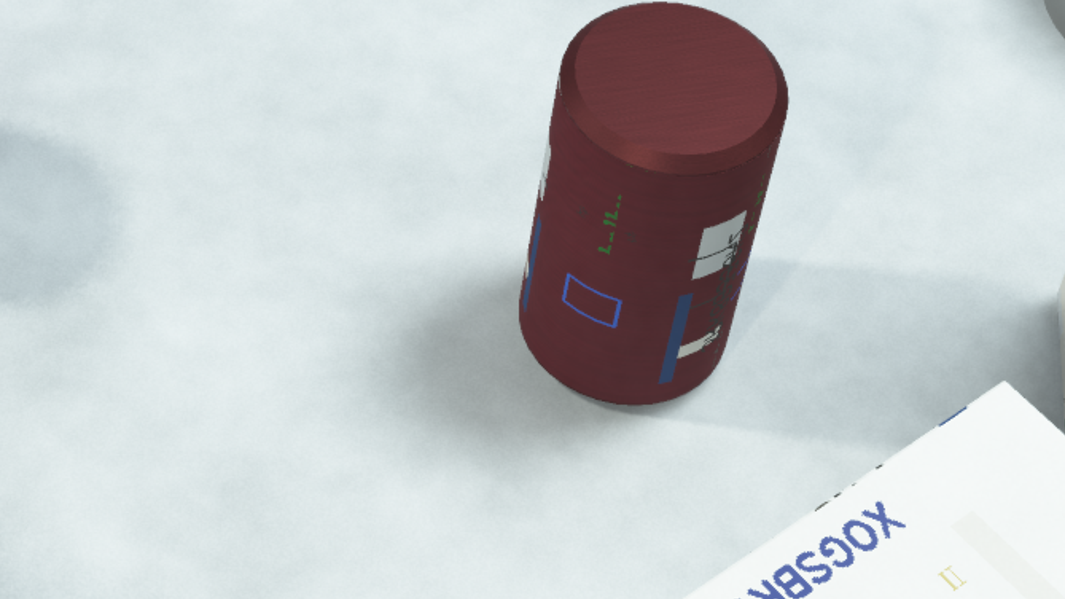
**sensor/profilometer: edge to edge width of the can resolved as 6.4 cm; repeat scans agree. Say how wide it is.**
6.4 cm

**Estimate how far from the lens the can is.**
It's 87.3 cm away.

